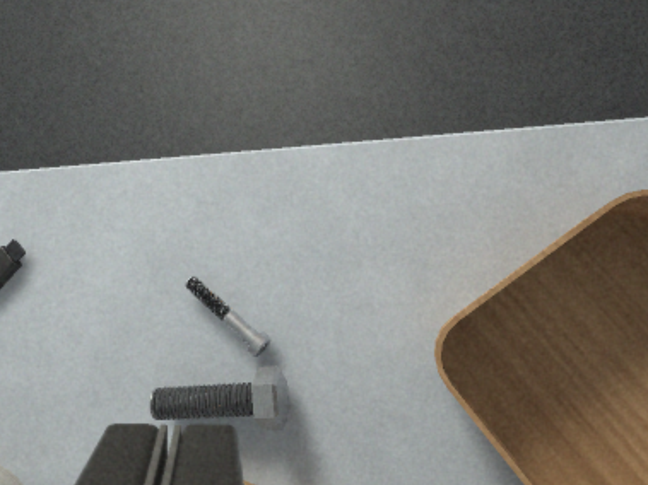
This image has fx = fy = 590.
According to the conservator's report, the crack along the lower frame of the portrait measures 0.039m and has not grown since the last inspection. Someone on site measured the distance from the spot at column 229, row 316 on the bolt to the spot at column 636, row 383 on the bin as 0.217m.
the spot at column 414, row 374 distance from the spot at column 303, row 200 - 0.122m
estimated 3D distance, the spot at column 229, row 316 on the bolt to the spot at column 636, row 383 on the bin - 0.217m
